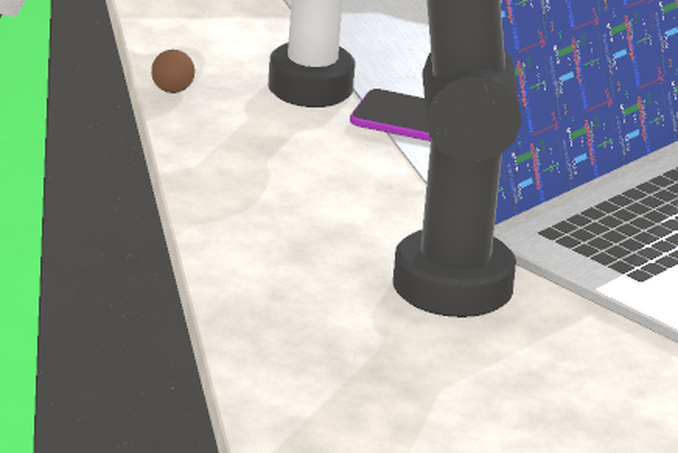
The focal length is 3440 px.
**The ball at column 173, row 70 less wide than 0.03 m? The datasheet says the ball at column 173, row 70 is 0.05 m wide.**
no

